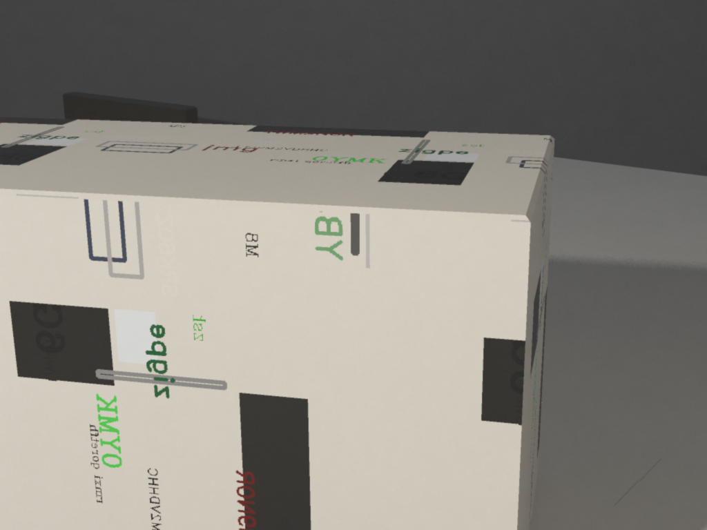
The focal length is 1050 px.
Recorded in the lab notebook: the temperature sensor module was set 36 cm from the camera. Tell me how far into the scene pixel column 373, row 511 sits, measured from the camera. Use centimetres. 17 cm
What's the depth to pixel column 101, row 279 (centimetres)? 16.9 cm
